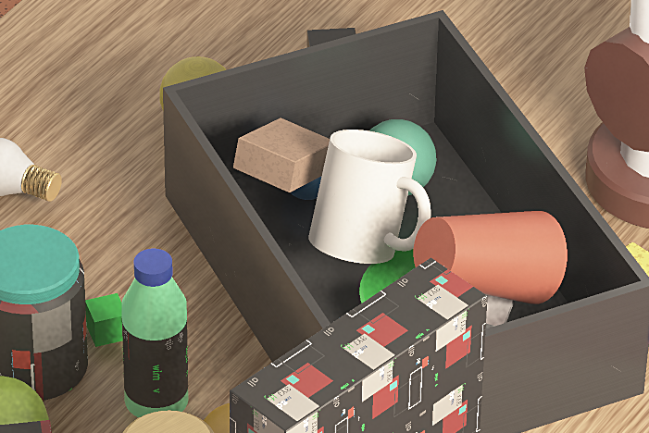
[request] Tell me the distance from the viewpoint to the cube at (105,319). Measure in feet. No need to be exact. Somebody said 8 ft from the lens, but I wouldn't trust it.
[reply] 10
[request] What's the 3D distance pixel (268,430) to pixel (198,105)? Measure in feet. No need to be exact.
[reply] 2
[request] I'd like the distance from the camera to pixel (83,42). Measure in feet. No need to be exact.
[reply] 11
